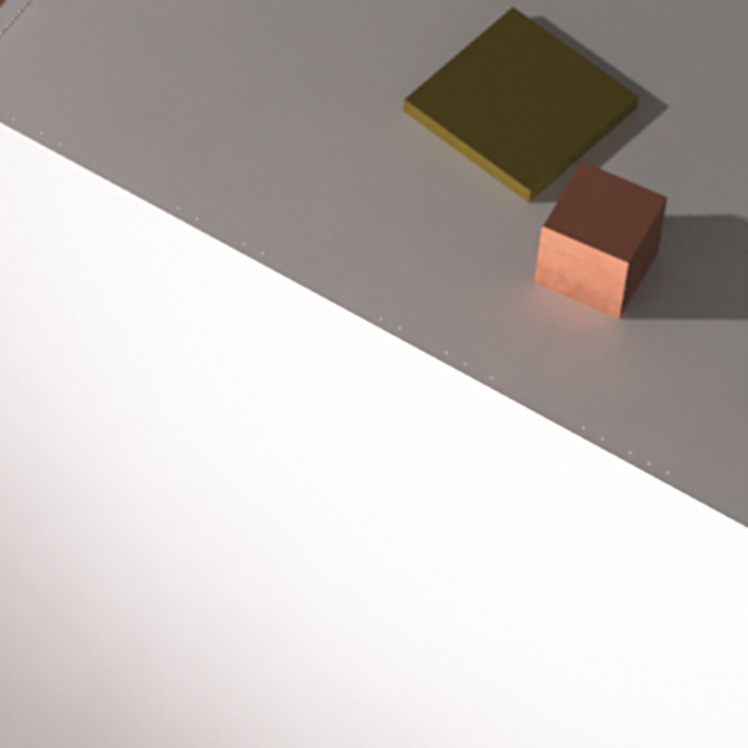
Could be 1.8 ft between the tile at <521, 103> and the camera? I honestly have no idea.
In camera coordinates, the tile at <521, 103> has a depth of 5.8 ft.
